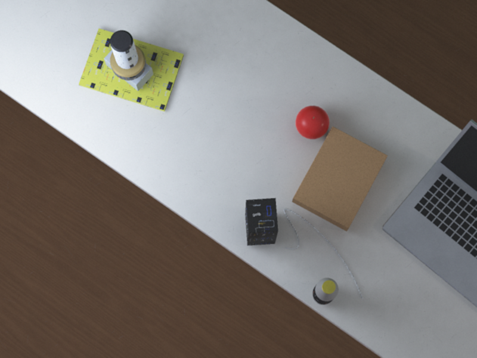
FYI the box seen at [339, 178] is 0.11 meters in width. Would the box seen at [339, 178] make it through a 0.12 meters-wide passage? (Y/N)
Y
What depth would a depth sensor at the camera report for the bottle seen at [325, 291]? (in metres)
1.77 meters
